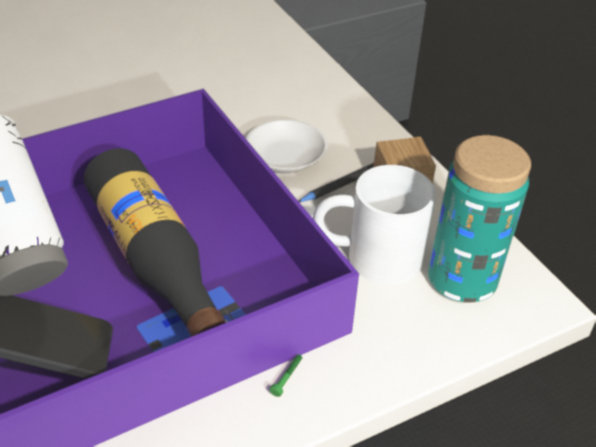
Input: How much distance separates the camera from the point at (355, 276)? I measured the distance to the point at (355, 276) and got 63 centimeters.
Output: 63 centimeters
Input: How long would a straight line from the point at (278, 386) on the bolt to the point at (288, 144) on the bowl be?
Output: approximately 32.5 centimeters
